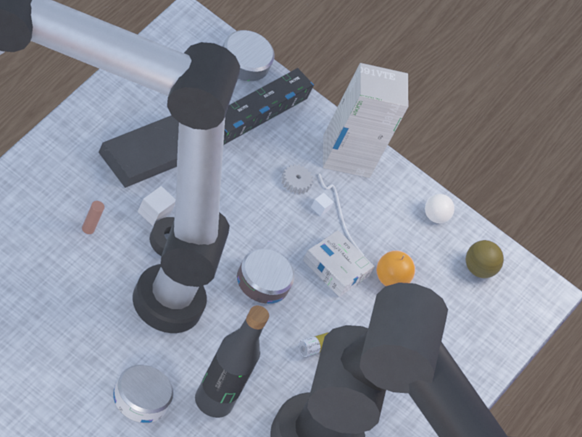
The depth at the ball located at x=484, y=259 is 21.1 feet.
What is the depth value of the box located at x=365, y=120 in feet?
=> In camera coordinates, the box located at x=365, y=120 has a depth of 21 feet.
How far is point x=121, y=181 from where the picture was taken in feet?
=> Along the camera's viewing axis, point x=121, y=181 is 20.8 feet out.
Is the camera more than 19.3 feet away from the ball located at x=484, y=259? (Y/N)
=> Y
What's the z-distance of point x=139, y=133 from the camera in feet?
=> Point x=139, y=133 sits 21 feet from the camera.
